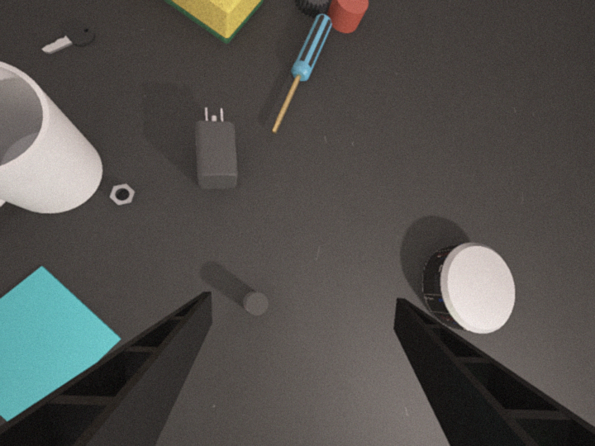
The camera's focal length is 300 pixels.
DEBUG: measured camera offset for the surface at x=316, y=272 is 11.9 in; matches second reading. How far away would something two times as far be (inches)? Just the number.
23.8
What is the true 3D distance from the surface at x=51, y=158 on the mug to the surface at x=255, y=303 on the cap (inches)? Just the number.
6.9
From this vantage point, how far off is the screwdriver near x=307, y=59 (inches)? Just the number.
12.7
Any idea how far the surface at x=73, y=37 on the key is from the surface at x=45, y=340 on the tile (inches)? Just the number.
10.6
